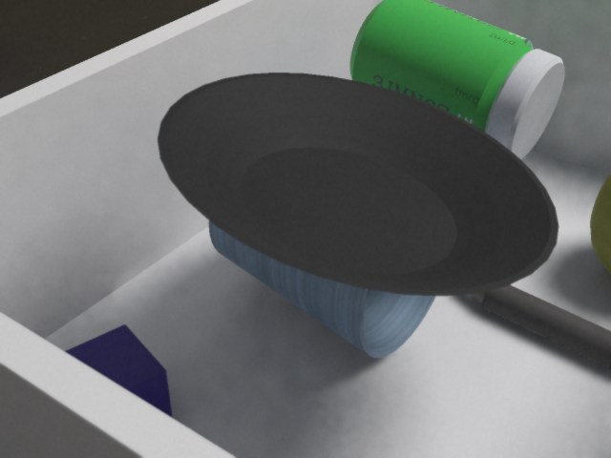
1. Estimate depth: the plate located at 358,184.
359 millimeters or so.
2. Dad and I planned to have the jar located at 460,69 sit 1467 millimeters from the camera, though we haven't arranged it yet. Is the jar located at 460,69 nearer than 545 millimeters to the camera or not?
yes
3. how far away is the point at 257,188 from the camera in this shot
340 millimeters.
